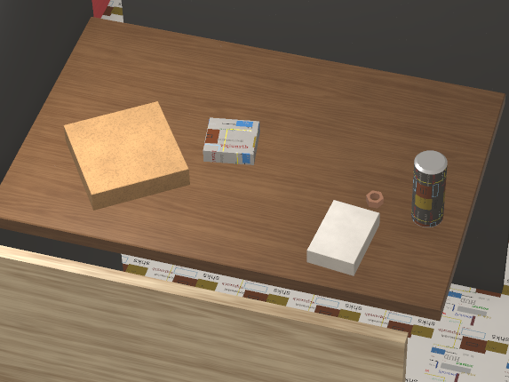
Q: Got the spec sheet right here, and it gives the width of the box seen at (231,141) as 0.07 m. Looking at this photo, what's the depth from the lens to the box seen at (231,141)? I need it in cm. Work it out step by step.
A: Actual size ~ 7.0 cm, as given
Edges: (205, 139), (257, 143)
Size in pixels = sqrt((257 - 205)**2 + (143 - 139)**2) = 52 px
Focal length ~ 1850 px
Distance = focal length * actual size / size in pixels = 1850 * 7.0 / 52 = 249.0 cm
